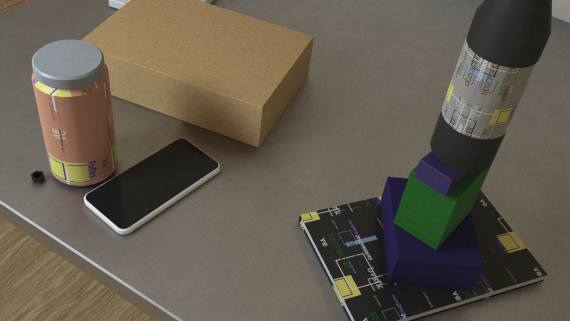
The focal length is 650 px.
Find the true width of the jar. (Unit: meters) ~0.073 meters.
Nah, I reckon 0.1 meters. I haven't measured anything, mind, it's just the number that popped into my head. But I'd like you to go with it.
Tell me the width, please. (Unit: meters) ~0.073 meters.
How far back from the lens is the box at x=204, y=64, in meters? ~0.805 meters.
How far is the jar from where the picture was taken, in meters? ~0.645 meters.
